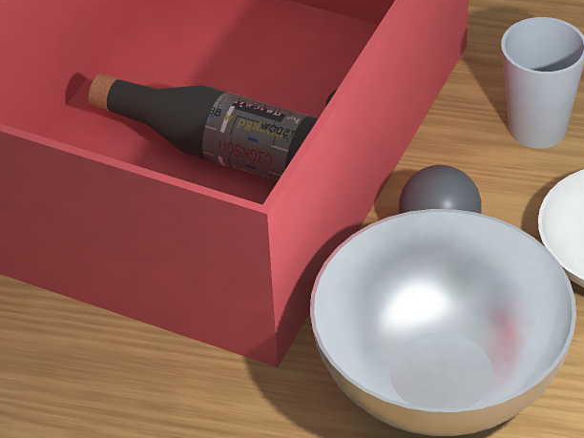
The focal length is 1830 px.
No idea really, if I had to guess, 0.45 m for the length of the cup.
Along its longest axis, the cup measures 0.11 m.
